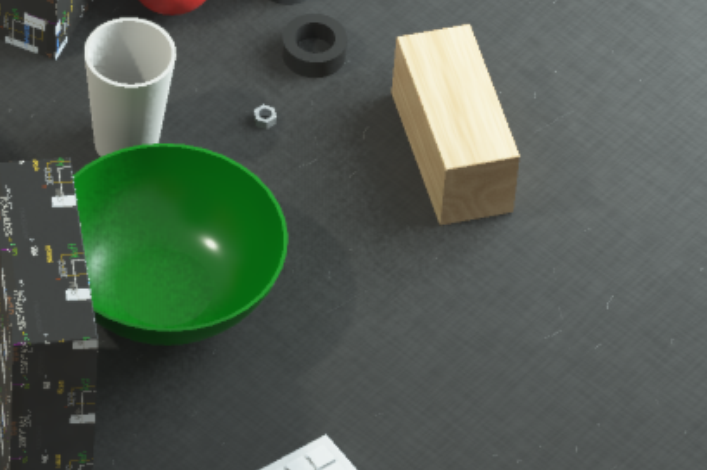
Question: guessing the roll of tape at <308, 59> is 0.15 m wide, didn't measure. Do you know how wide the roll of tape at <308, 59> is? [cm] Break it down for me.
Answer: Depth ≈ 531.7 cm
Edge pixels: (282, 45), (346, 45)
Span in pixels = 346 − 282 = 64 px
Focal length ≈ 6780 px
Actual span = depth × span in pixels ÷ focal length = 531.7 × 64 ÷ 6780 = 5.0 cm
